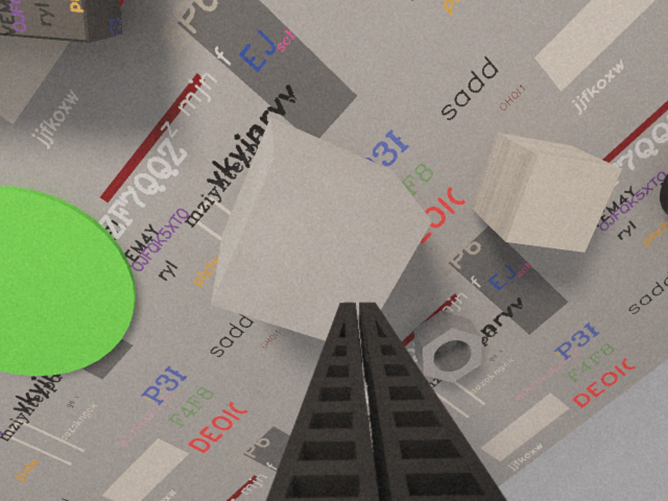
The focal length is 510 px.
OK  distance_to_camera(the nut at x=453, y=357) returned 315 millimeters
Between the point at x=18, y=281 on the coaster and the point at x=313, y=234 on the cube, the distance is 167 millimeters.
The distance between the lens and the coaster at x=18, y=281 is 258 millimeters.
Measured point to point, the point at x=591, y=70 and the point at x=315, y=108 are 139 millimeters apart.
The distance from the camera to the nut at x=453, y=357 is 315 millimeters.
